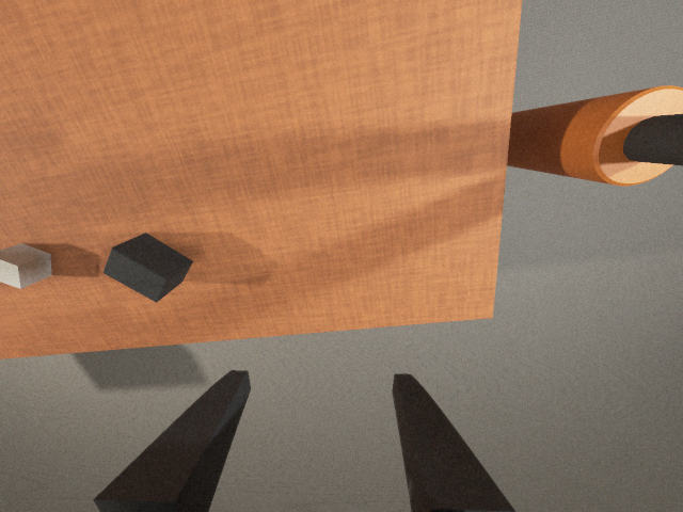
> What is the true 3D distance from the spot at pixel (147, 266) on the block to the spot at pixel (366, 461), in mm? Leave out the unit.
2430
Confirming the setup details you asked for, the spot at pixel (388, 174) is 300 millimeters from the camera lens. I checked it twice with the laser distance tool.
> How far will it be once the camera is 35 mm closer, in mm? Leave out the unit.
265
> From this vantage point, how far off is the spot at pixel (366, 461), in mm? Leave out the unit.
2066
